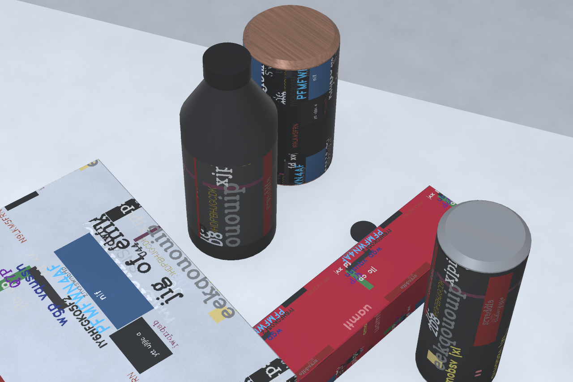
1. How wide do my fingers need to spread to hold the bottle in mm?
62 mm
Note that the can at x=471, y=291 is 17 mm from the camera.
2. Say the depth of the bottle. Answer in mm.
726 mm
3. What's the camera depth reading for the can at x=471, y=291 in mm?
That 17 mm doesn't fit this picture. I'd estimate 649 mm.
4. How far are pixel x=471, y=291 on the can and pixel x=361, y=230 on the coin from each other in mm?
181 mm
